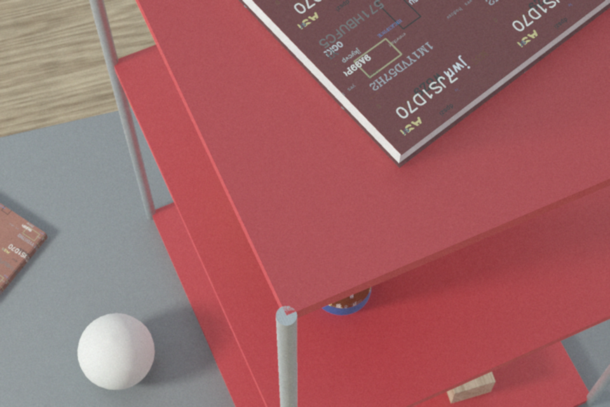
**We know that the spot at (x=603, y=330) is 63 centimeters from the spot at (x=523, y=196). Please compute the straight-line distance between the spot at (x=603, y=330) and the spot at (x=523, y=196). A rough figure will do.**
63 centimeters

